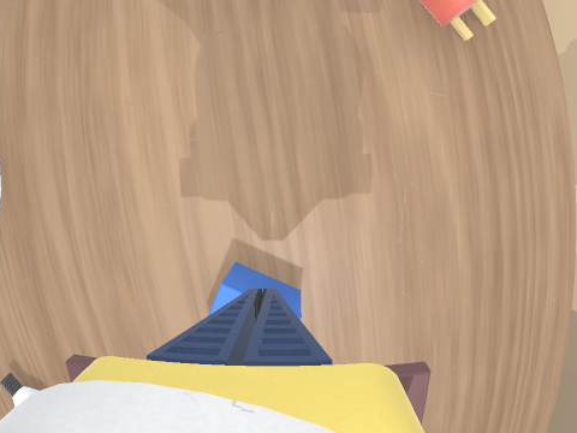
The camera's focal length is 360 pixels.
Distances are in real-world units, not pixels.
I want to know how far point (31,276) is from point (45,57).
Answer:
Approx. 0.17 m
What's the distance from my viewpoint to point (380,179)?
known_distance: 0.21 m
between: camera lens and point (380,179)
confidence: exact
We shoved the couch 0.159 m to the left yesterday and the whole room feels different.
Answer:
0.21 m
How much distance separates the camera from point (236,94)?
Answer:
Approx. 0.205 m
